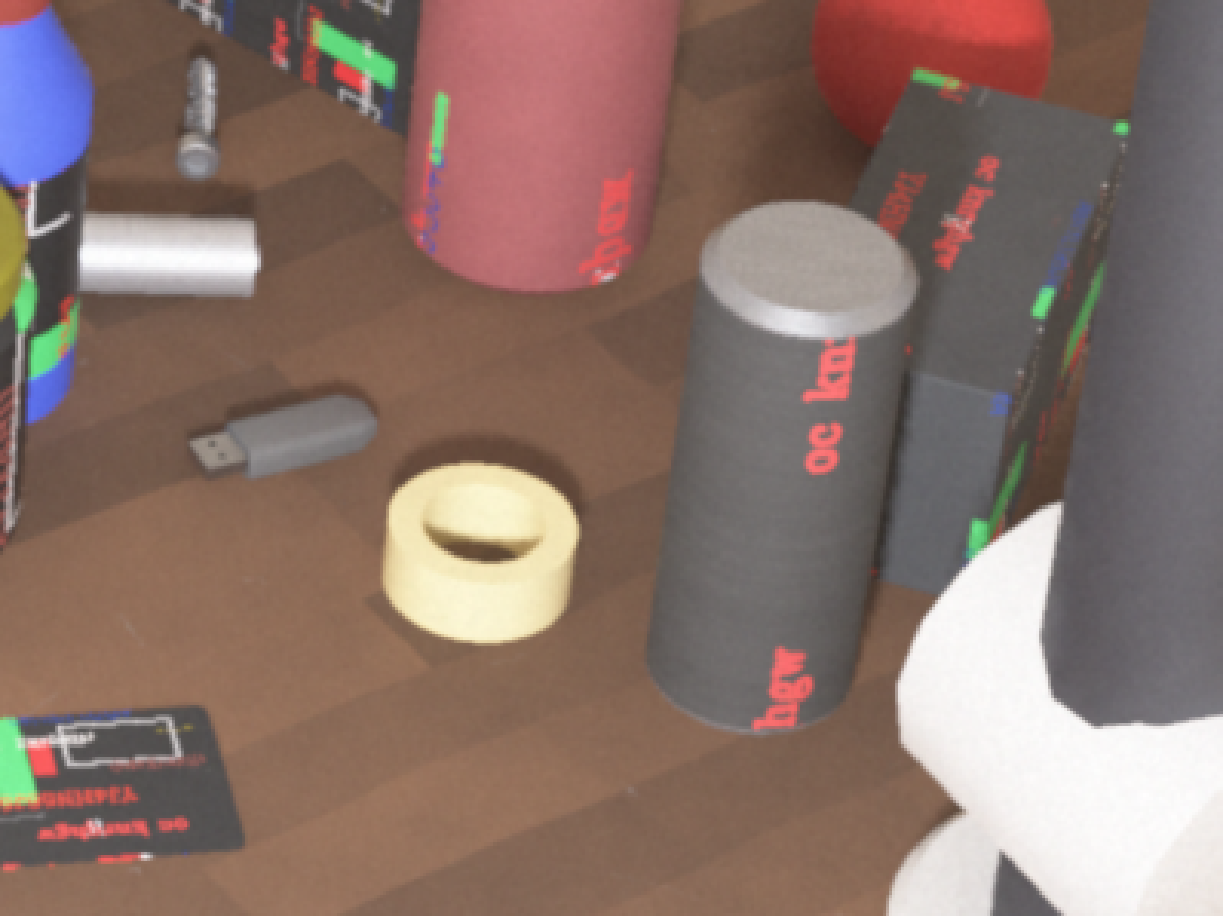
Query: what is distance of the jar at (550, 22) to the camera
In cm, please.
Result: roughly 187 centimeters
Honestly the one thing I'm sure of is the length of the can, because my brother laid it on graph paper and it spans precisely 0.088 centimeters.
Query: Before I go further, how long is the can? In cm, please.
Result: 0.088 centimeters can't be right. It looks like about 14 centimeters.
